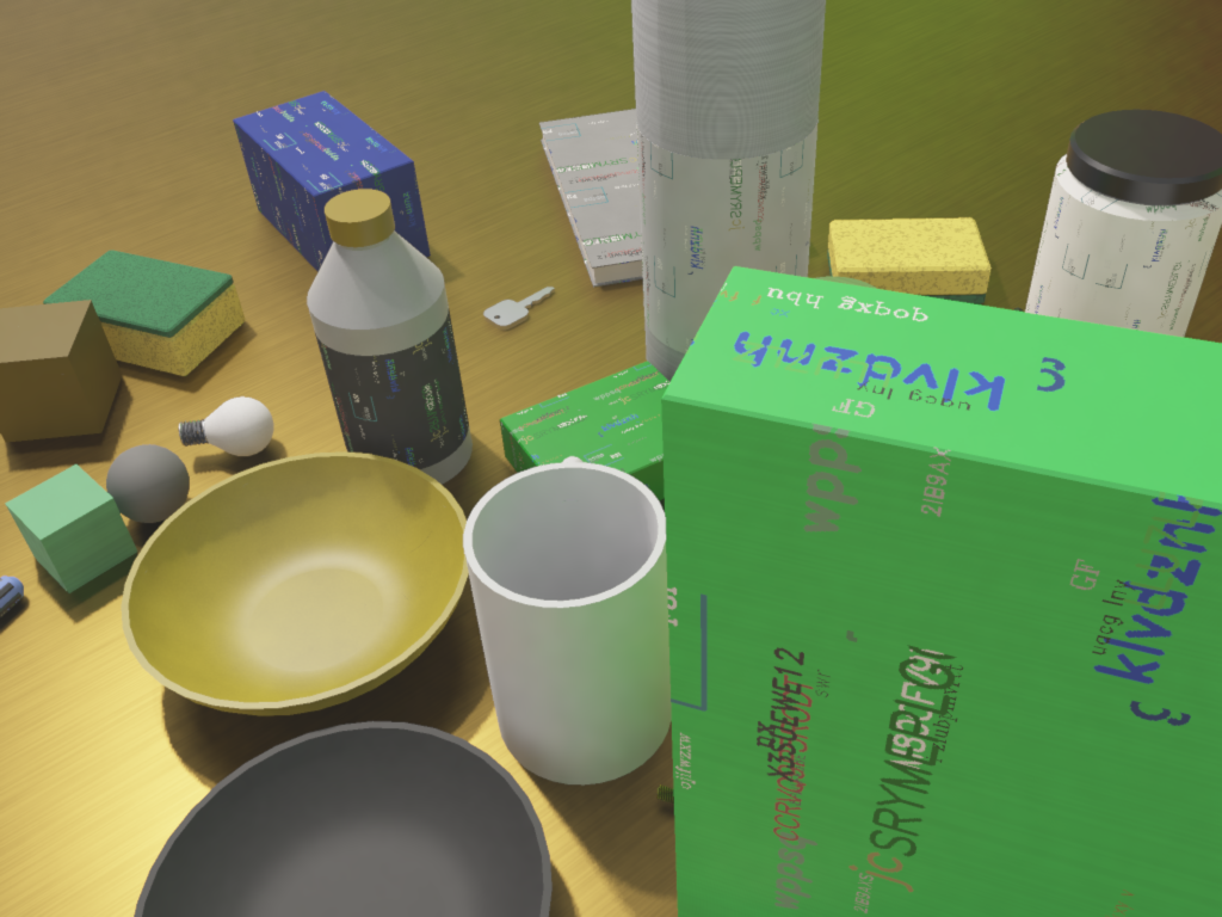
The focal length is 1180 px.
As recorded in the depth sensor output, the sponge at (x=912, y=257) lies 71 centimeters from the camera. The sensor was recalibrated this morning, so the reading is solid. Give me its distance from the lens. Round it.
71 centimeters, going by the figure you gave.
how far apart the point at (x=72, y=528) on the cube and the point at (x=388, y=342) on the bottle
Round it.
I get 17 centimeters.
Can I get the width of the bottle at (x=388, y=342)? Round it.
6 centimeters
